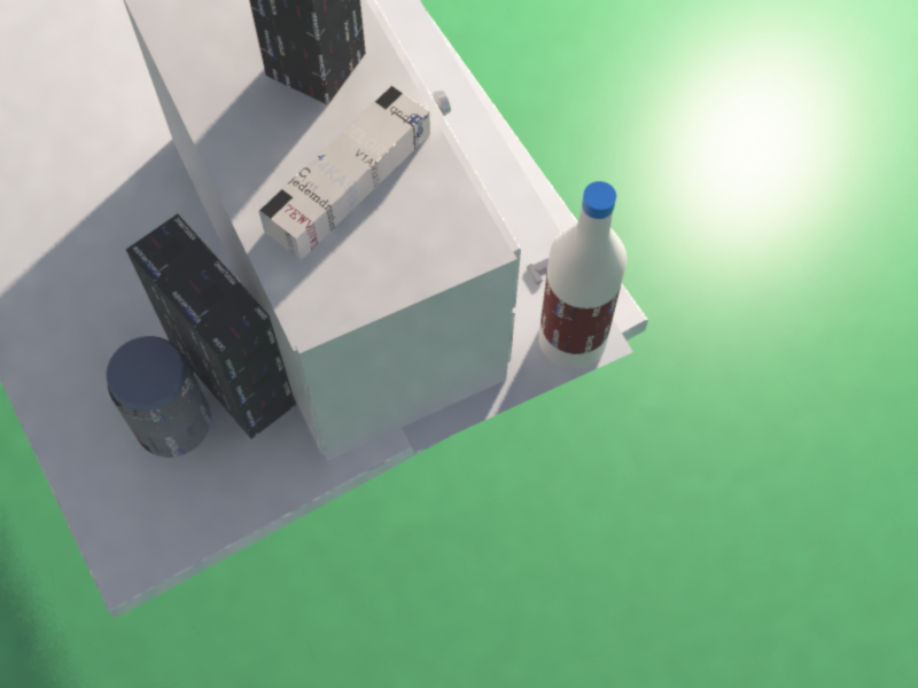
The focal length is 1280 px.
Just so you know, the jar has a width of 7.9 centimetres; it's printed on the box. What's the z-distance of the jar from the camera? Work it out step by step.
Physical size ~ 7.9 cm (given)
Endpoints: (122, 415), (196, 378)
Size in pixels = sqrt((196 - 122)**2 + (415 - 378)**2) = 83 px
Depth = focal length * physical size / size in pixels = 1280 * 7.9 / 83 = 121.8 cm
